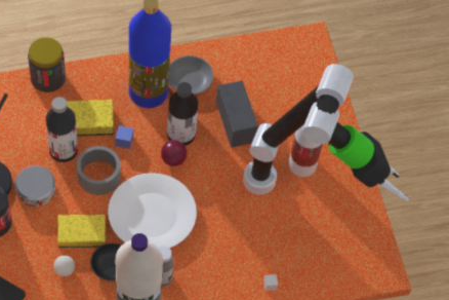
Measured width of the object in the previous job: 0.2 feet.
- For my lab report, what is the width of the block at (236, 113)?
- 0.2 feet
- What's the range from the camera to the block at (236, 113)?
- 8.5 feet
